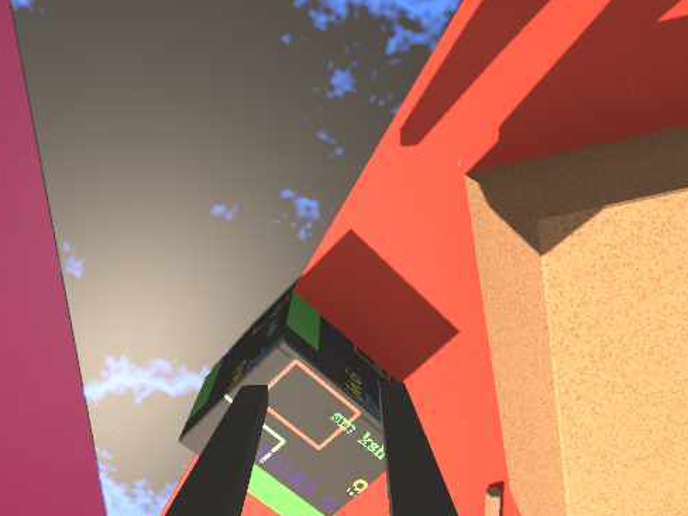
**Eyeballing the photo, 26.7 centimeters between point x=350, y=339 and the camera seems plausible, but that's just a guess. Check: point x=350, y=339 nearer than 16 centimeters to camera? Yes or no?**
No.

